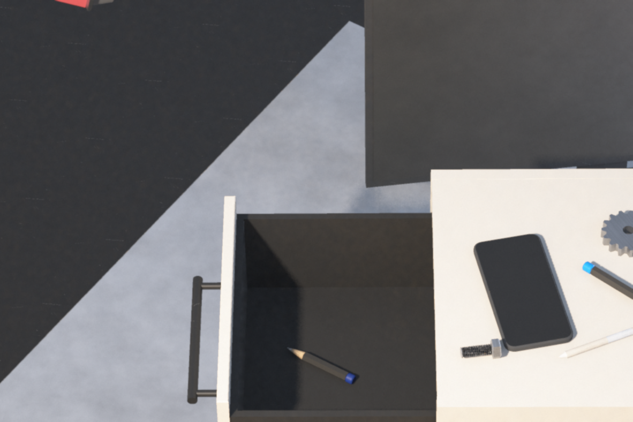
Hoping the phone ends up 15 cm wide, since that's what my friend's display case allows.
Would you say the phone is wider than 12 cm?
Nope
